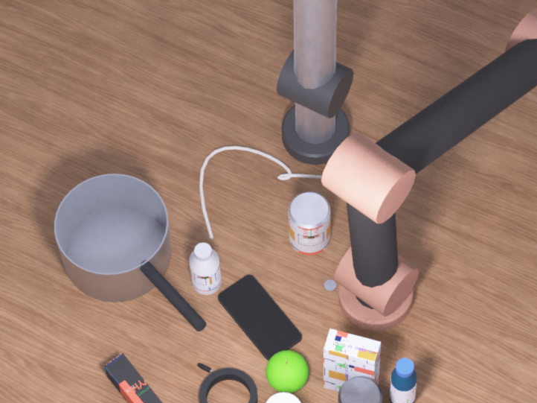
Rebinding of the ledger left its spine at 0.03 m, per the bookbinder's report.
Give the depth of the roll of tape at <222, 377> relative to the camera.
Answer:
~3.4 m.
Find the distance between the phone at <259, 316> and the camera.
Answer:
~3.47 m.
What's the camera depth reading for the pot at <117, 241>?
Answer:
~3.55 m.
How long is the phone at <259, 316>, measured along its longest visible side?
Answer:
~0.16 m.
